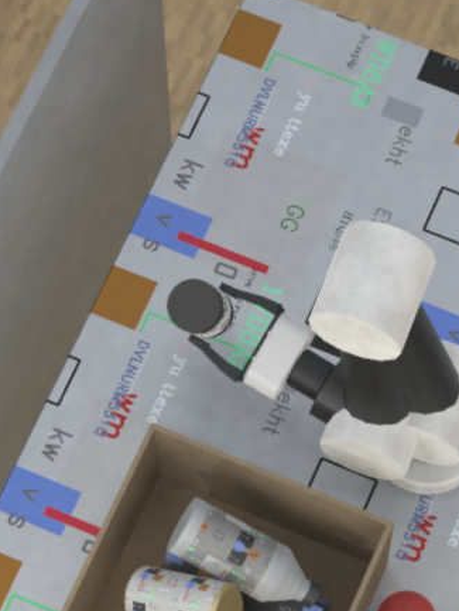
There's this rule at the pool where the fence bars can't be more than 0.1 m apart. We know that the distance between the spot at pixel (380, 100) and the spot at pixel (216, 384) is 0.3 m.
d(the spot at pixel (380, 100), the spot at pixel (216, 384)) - 0.3 m.
